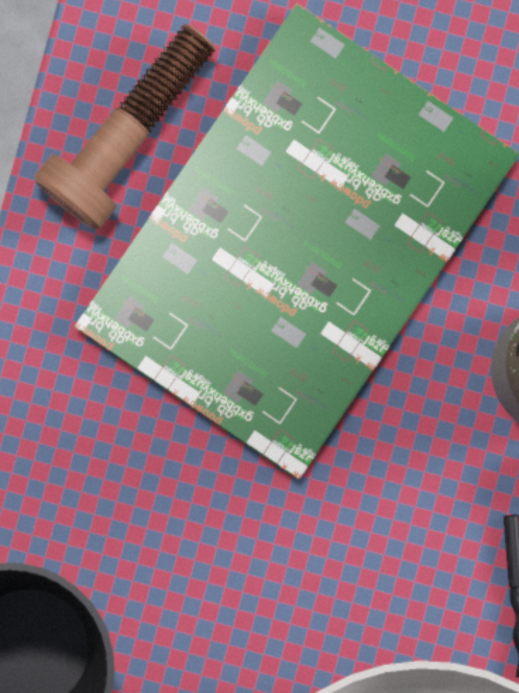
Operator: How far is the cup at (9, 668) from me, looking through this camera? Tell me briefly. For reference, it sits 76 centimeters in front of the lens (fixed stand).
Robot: Depth: 76 centimeters.
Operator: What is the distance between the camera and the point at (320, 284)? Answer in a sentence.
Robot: That's 77.1 centimeters.
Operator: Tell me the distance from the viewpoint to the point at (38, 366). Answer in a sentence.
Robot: It's 77.4 centimeters away.
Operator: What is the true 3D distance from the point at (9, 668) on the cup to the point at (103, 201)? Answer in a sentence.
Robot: It comes to 19.5 centimeters.
